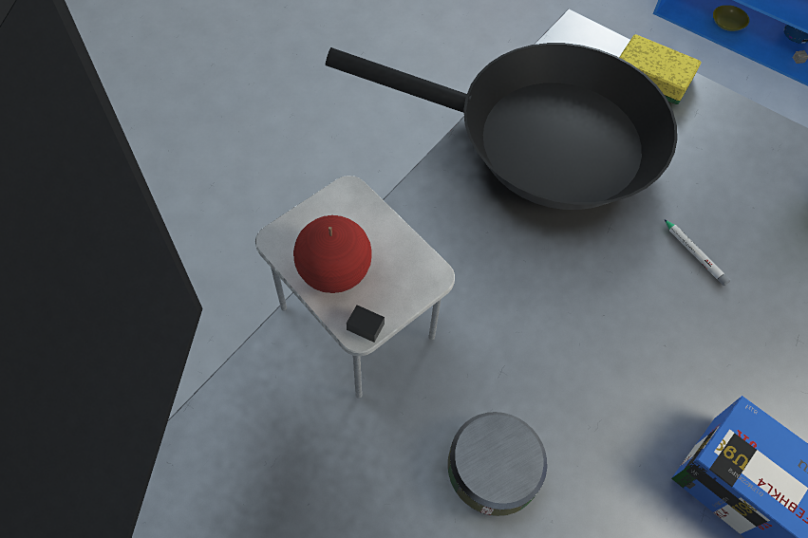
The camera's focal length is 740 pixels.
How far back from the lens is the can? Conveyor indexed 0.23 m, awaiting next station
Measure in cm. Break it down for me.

Actual span ≈ 8.4 cm
Edges: (460, 427), (532, 499)
Span in pixels = √((532 − 460)² + (499 − 427)²) = 102 px
Depth = focal length × actual span ÷ span in pixels = 740 × 8.4 ÷ 102 = 60.9 cm
